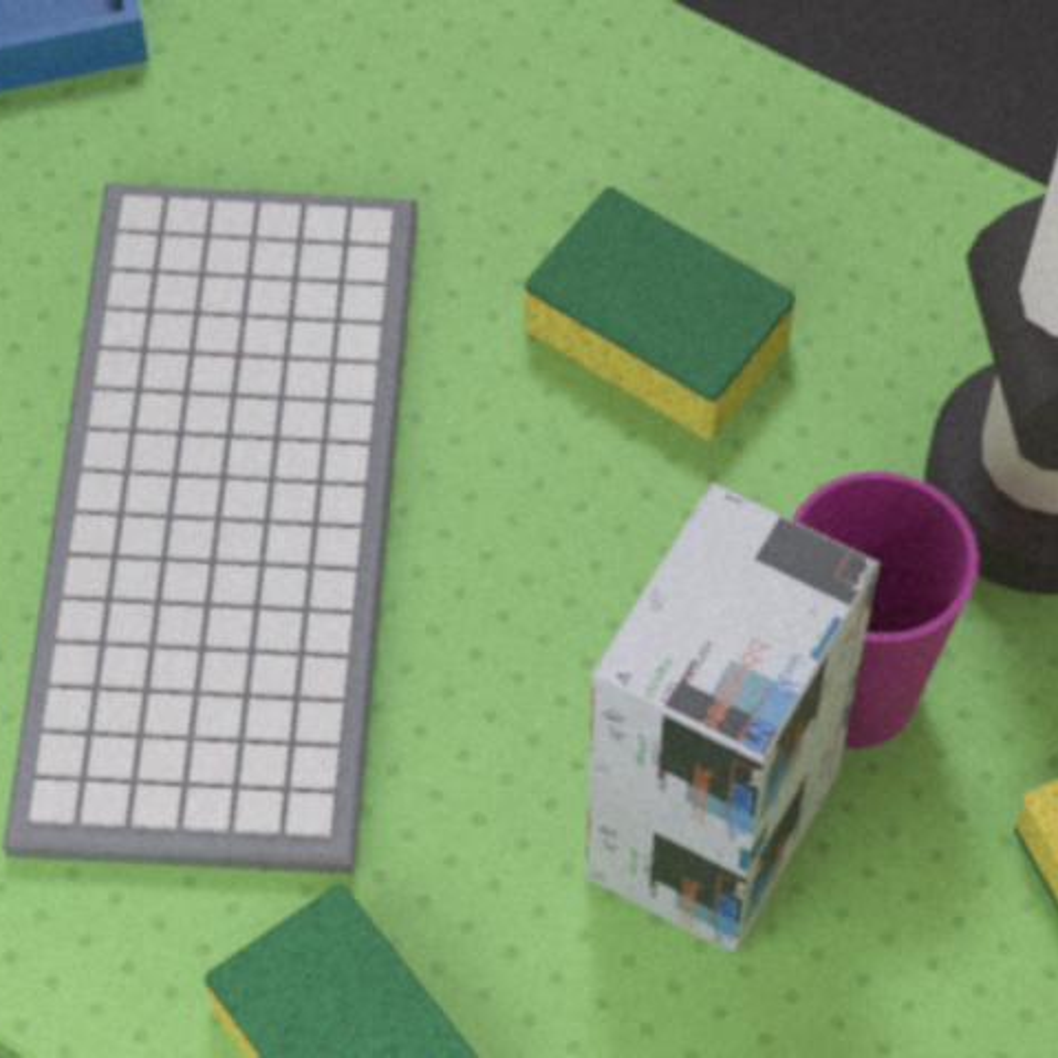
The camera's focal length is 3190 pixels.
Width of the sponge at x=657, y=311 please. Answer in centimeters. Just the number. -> 6.9
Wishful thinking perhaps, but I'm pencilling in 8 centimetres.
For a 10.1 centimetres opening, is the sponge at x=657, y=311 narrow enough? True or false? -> True
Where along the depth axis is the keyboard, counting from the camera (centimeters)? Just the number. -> 124.9
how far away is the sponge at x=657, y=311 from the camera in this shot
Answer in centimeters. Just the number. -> 128.4
